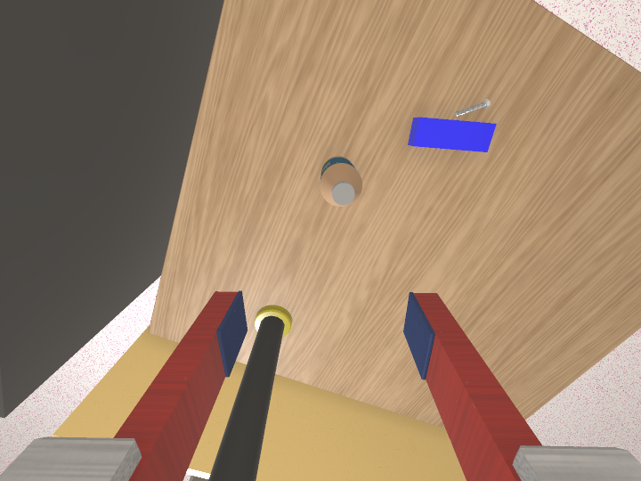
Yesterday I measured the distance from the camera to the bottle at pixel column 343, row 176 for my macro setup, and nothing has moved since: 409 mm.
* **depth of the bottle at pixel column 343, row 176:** 409 mm
